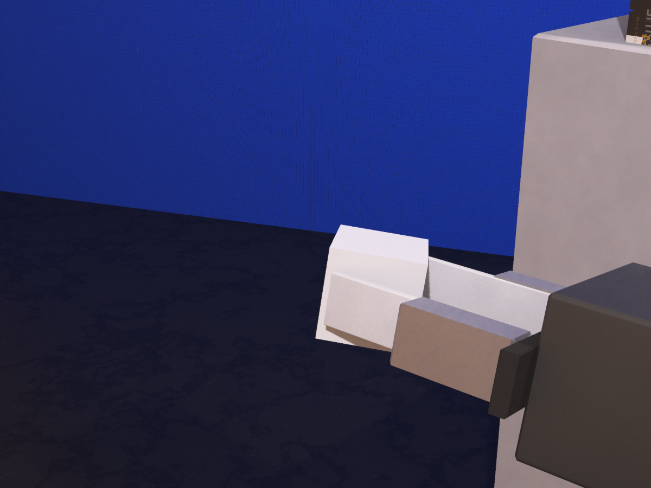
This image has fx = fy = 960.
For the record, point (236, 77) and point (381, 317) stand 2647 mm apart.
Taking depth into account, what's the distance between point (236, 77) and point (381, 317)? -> 2647 mm
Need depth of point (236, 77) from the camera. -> 2879 mm
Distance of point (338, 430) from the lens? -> 1946 mm
